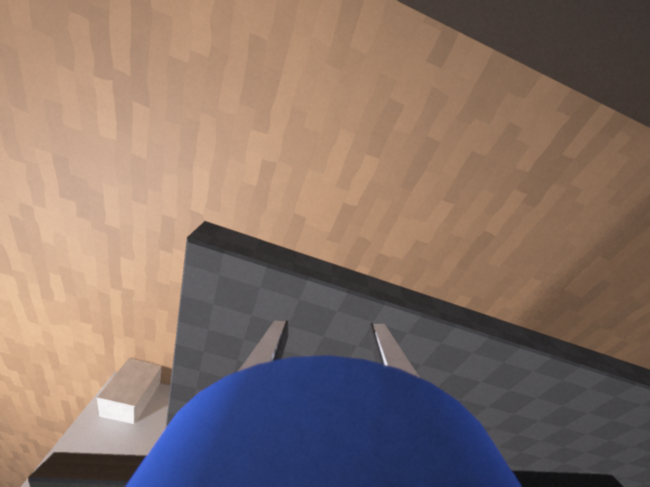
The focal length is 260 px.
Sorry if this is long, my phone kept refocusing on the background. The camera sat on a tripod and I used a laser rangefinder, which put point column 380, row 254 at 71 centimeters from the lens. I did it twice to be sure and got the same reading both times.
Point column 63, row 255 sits 75.9 centimeters from the camera.
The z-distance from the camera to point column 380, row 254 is 71 centimeters.
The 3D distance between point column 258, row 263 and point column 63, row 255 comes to 97.7 centimeters.
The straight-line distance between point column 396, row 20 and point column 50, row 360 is 160 centimeters.
